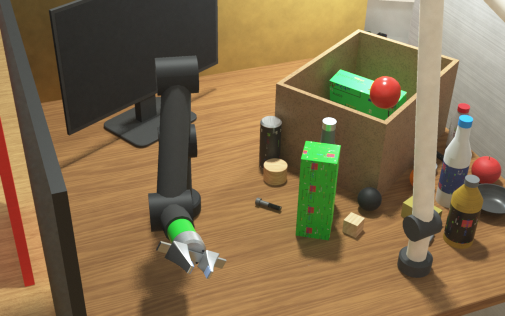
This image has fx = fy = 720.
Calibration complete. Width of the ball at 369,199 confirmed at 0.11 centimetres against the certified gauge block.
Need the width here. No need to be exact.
I think there's been a mix-up: it looks like 6 centimetres, not 0.11 centimetres.

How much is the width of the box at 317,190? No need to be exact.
About 8 centimetres.

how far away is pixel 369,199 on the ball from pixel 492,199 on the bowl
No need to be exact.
About 32 centimetres.

